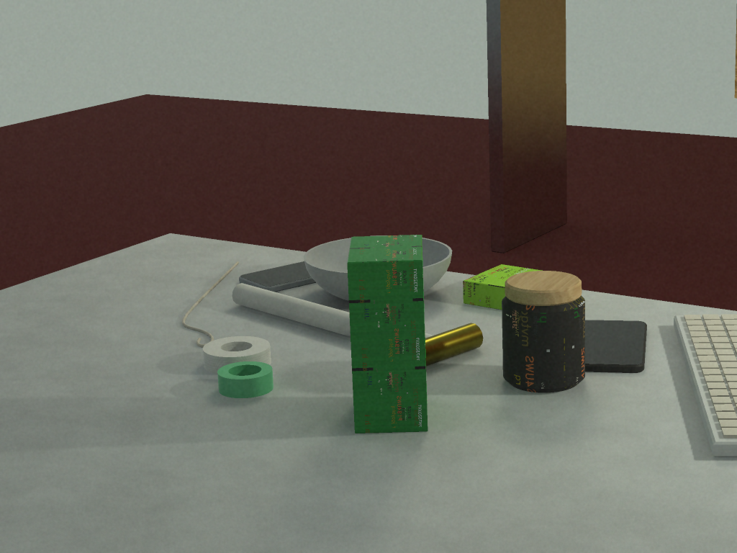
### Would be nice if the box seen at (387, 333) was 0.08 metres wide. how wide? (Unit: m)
0.06 metres.

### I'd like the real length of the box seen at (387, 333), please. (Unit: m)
0.18 metres.

